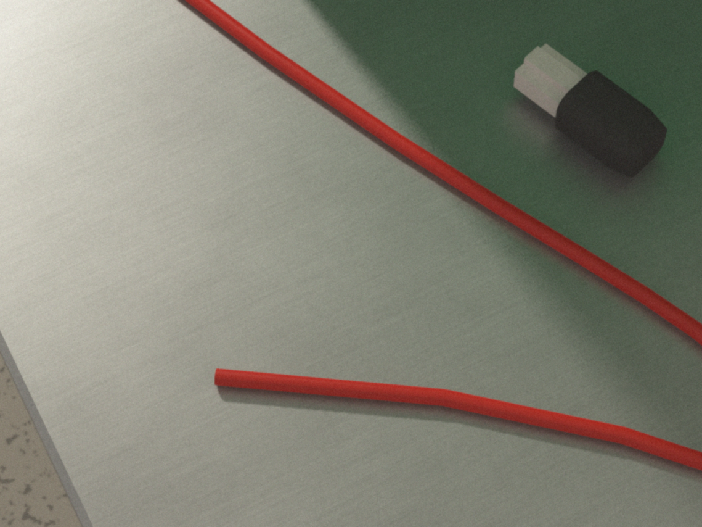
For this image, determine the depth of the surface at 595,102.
0.431 m.

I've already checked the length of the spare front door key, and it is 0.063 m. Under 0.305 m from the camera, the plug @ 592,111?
No.

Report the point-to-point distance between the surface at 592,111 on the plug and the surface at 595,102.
0.003 m.

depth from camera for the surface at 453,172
0.435 m.

